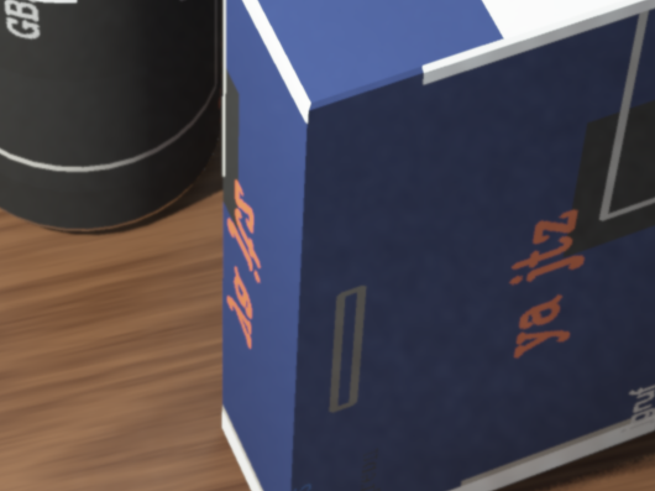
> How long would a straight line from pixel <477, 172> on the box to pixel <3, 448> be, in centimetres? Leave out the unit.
16.6
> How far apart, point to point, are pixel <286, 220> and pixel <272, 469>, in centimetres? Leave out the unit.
9.9
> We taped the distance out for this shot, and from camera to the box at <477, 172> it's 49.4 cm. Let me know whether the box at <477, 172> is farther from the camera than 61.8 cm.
no
